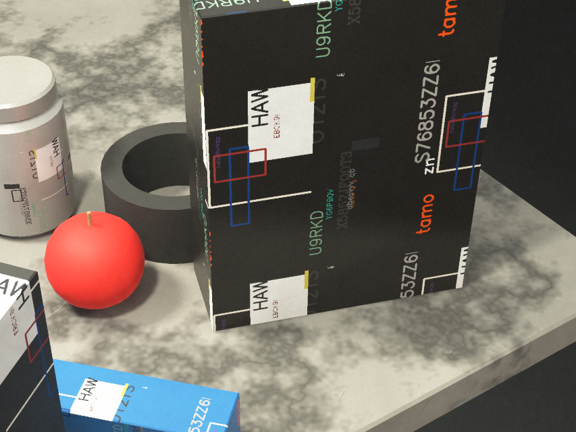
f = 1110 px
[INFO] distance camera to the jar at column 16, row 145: 73.8 cm
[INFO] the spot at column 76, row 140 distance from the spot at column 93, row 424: 33.6 cm
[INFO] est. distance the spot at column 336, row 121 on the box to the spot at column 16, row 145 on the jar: 23 cm
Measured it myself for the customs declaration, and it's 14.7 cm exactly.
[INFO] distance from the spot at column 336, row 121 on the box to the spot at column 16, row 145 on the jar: 14.7 cm
